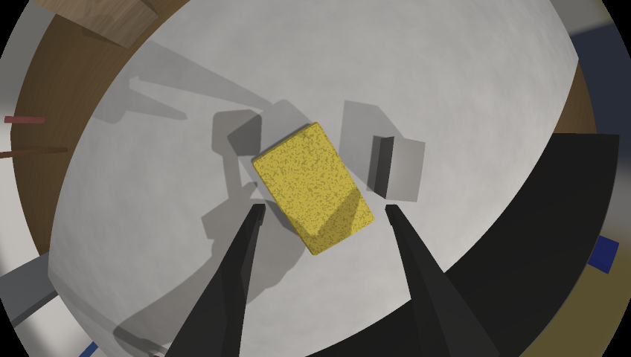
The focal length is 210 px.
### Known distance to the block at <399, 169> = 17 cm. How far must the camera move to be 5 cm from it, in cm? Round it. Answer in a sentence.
That comes to 12 cm.

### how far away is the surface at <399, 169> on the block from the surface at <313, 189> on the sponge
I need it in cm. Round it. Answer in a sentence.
It comes to 8 cm.

